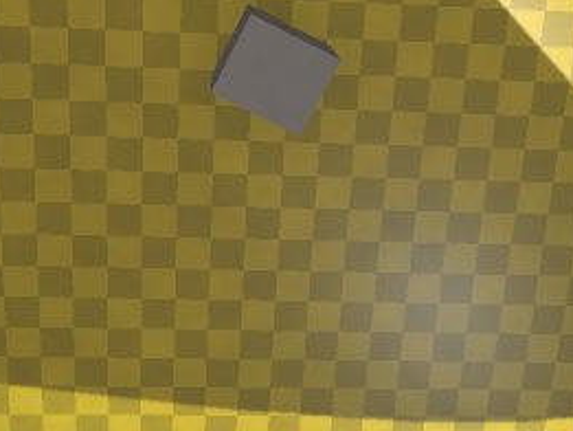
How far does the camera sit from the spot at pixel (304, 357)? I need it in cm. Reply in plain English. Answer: Close to 50.4 cm.
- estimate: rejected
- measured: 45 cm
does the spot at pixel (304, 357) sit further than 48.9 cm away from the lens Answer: No
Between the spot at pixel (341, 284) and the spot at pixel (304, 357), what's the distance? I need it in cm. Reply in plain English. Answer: It comes to 4.6 cm.
